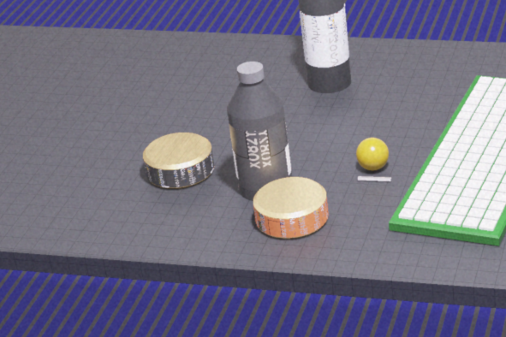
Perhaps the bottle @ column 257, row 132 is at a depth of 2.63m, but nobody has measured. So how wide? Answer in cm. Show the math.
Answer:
Distance ~ 163.2 cm
Edge pixels: (230, 134), (285, 126)
Size in pixels = sqrt((285 - 230)**2 + (134 - 126)**2) = 56 px
Focal length ~ 1400 px
True size = distance * size in pixels / focal length = 163.2 * 56 / 1400 = 6.5 cm
